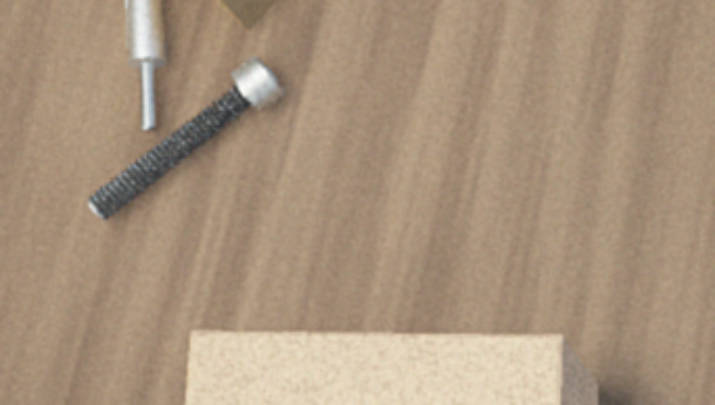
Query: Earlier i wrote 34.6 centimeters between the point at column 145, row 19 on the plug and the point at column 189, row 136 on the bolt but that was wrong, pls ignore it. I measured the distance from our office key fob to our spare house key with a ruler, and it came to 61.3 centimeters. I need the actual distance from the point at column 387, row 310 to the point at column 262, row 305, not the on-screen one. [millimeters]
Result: ~31 mm
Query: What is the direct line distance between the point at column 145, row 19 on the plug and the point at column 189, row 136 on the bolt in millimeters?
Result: ~34 mm
